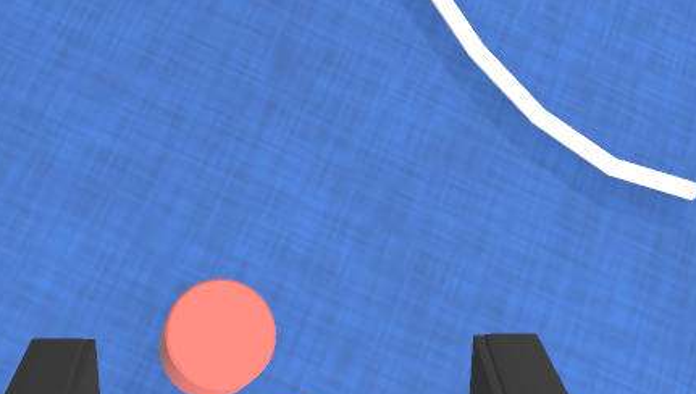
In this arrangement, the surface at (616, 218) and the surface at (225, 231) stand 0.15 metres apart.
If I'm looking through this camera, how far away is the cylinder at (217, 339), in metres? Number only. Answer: 0.337
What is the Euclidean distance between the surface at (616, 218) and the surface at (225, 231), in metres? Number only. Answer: 0.15
